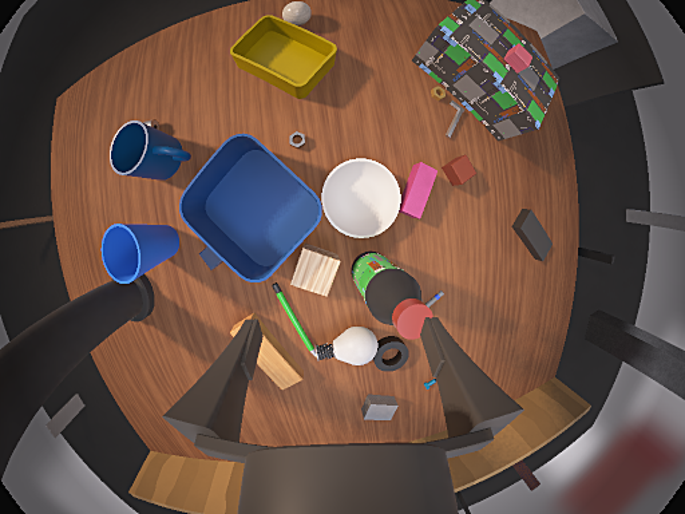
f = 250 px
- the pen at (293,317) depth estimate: 34.3 cm.
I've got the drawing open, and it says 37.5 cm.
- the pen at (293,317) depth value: 37.5 cm.
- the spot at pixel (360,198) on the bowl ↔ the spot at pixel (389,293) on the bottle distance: 17.4 cm.
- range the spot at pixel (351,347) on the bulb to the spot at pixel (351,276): 10.6 cm.
